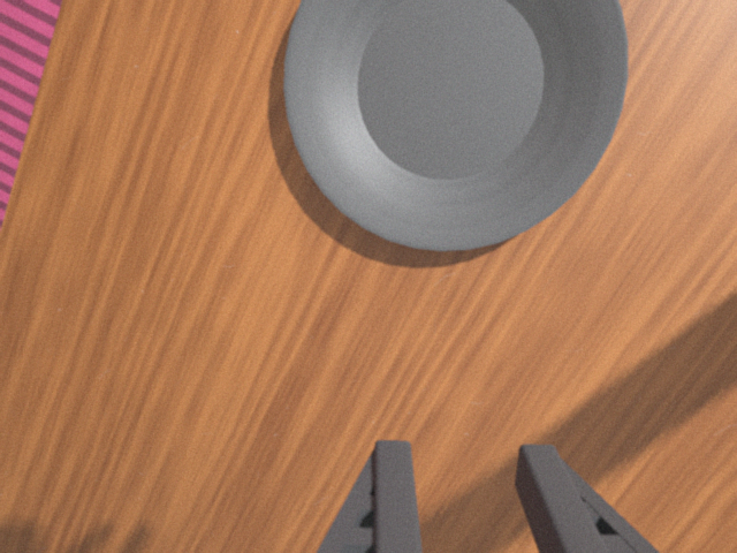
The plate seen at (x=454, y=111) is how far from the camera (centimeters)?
The depth is 34.7 centimetres.

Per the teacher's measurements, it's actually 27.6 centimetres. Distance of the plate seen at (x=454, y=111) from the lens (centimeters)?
27.6 centimetres.

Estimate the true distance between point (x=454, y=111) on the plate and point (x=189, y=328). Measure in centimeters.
It comes to 20.1 centimetres.

